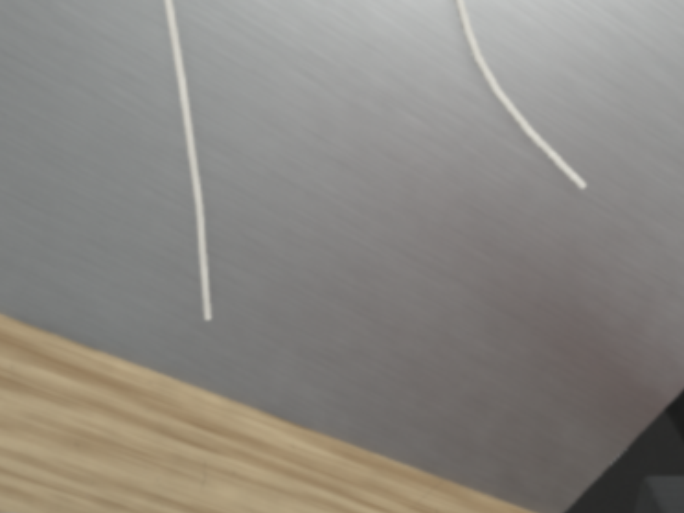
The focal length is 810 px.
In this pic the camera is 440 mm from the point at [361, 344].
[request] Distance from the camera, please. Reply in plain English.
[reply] 440 mm from the camera.
